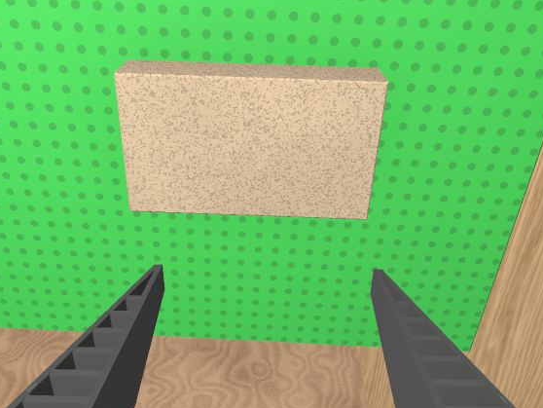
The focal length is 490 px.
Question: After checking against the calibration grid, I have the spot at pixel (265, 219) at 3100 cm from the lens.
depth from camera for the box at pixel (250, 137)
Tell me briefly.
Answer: Somewhere near 22.1 cm.

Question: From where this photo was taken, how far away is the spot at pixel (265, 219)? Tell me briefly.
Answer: About 27.3 cm, going by the photo. Is 3100 cm a typo?

